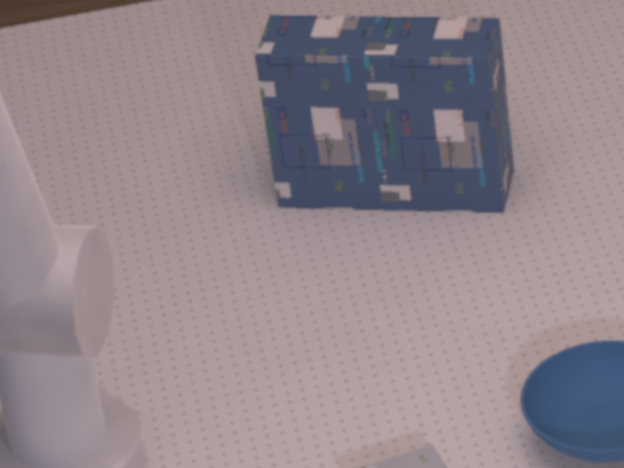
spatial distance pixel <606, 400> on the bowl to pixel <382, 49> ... 0.4 m
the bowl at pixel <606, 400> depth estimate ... 2.4 m
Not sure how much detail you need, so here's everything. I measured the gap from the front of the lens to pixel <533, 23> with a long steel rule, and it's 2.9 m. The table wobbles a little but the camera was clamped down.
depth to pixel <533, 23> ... 2.9 m
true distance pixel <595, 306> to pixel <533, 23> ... 0.4 m
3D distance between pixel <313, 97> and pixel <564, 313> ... 0.3 m
